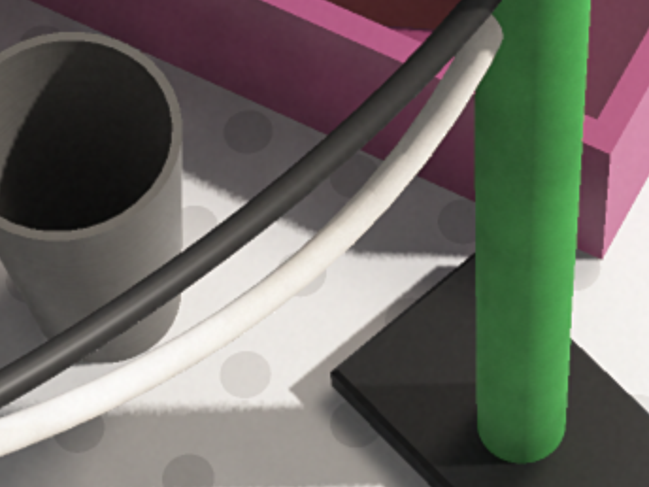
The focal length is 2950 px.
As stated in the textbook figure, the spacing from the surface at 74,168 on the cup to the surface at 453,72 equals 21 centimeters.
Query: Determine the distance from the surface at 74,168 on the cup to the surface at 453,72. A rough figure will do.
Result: 21 centimeters
